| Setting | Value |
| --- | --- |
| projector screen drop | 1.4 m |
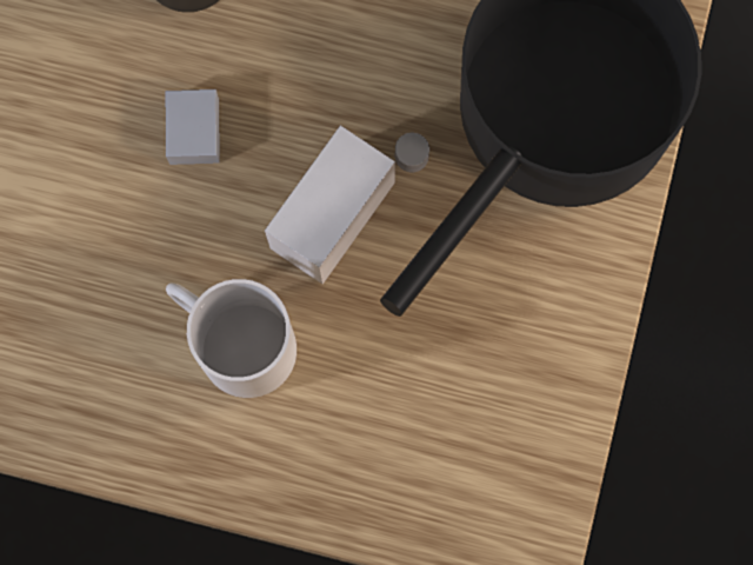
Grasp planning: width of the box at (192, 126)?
Somewhere near 0.05 m.

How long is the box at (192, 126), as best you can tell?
It measures roughly 0.06 m.

